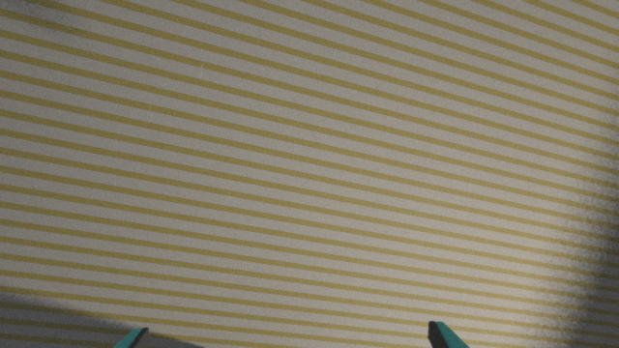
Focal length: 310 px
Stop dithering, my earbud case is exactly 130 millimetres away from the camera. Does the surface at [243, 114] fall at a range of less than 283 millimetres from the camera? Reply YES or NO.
YES
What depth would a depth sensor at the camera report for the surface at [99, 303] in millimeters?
217 millimetres
